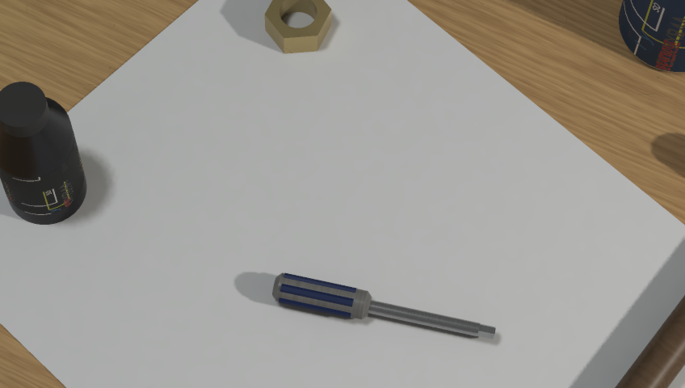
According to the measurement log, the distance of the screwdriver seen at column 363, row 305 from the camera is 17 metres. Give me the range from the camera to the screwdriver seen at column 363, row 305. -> It looks closer to 1.052 metres, so I'd double-check that 17 metres.
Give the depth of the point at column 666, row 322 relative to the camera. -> 1.05 metres
